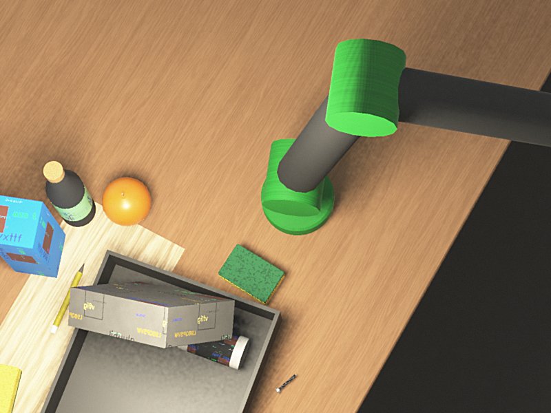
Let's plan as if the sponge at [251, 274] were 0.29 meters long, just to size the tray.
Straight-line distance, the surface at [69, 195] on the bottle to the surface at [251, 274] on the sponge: 0.33 meters.
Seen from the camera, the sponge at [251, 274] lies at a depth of 2.5 meters.
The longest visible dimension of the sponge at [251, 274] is 0.1 meters.
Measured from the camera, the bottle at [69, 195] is 2.42 meters away.
